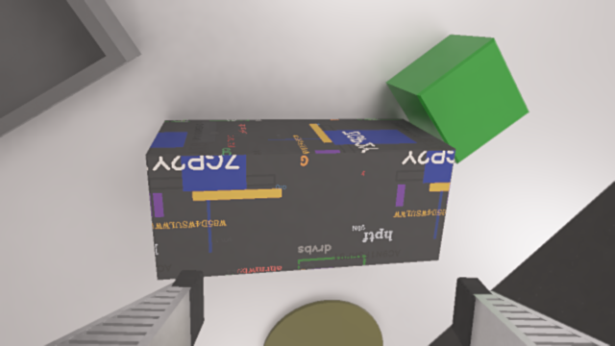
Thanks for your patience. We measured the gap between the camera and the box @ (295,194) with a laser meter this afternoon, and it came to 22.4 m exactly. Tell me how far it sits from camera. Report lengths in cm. Roughly 22.4 centimetres. The 22.4 m figure must have the wrong number or unit.
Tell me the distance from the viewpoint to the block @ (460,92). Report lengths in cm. 24.7 centimetres.
